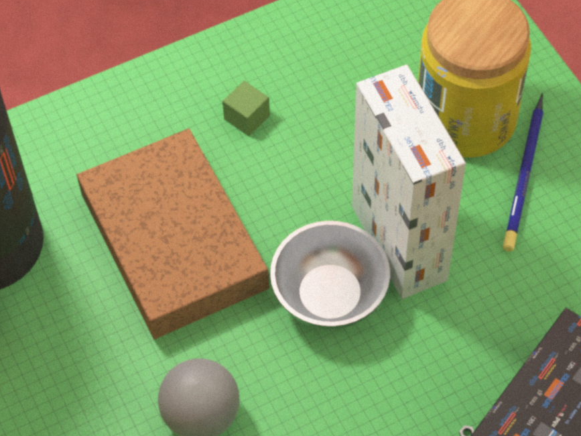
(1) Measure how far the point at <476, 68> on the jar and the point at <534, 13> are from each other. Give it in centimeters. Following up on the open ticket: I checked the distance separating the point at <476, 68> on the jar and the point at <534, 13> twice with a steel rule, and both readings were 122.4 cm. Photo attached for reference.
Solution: According to the information above, 122.4 cm.
